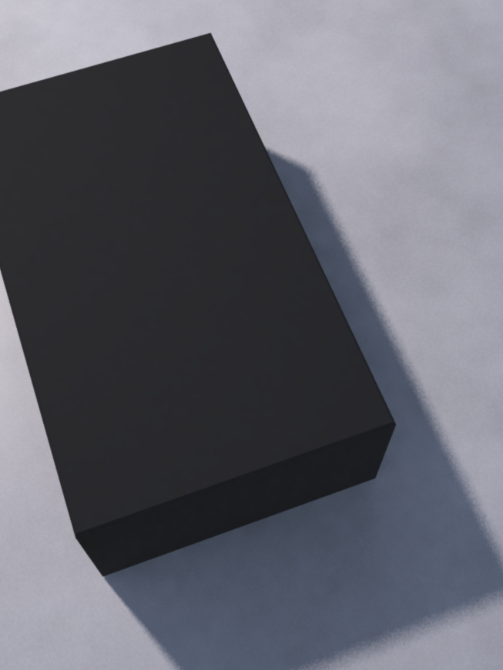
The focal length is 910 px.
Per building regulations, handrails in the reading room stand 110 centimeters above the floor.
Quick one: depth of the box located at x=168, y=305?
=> 26.4 centimeters.
